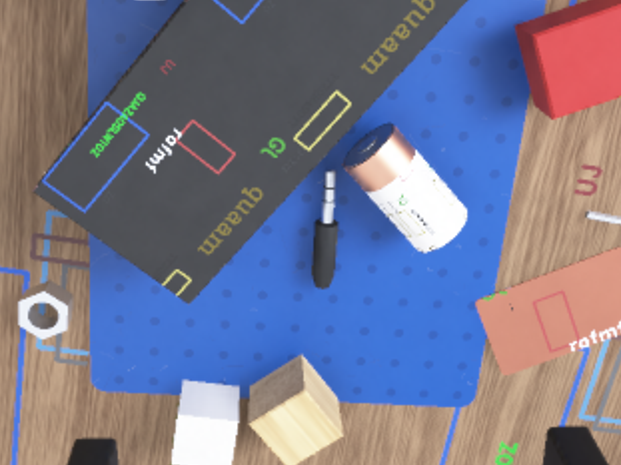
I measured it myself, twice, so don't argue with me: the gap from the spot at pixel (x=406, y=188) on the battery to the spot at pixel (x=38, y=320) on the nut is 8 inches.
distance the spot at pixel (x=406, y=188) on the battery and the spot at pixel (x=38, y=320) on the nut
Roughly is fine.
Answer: 8 inches
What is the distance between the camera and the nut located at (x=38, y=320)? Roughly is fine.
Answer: 17 inches
